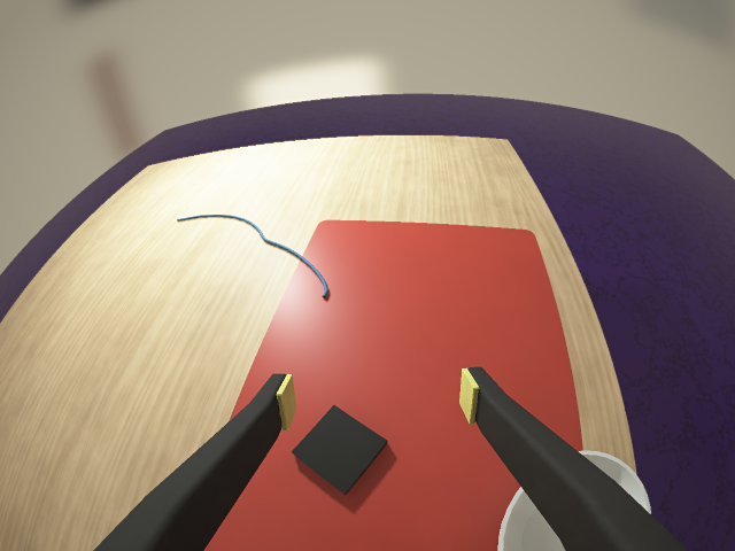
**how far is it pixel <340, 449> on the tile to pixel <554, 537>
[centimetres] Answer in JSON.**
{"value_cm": 17.2}

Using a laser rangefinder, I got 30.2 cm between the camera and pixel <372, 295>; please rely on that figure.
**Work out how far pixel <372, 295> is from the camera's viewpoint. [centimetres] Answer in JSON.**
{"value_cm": 30.2}

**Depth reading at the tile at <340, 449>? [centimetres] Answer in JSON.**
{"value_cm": 19.2}

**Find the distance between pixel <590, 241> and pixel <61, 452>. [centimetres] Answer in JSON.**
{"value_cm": 179.3}

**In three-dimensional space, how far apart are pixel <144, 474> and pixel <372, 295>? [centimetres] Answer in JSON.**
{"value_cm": 26.5}

